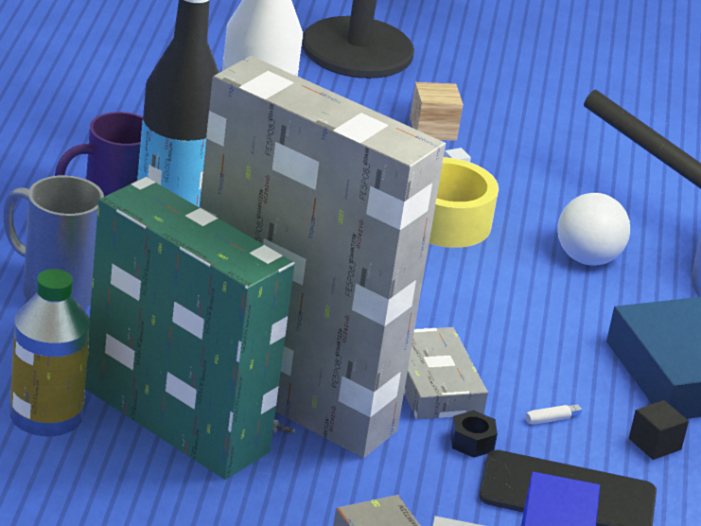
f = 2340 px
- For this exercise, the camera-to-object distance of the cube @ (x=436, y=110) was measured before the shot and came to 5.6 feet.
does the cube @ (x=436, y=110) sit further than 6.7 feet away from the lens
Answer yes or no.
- No.
